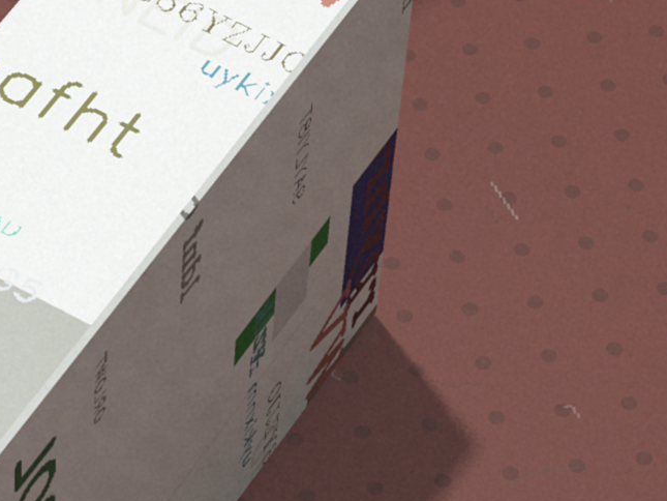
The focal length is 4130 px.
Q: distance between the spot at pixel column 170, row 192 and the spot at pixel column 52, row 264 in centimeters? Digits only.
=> 1.9
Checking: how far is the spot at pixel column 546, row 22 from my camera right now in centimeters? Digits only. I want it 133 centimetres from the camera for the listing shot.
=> 67.3
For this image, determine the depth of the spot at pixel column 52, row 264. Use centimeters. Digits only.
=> 52.2
